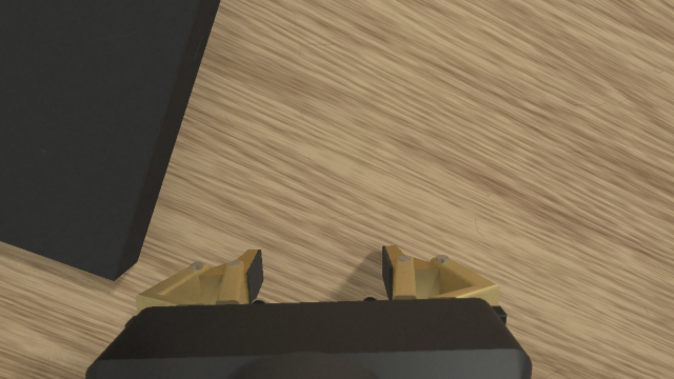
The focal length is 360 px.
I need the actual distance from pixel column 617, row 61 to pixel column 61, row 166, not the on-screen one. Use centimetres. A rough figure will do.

approximately 23 cm

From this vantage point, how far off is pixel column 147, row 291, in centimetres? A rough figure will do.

approximately 13 cm

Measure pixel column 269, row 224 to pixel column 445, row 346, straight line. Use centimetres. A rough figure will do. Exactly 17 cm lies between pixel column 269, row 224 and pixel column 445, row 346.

17 cm

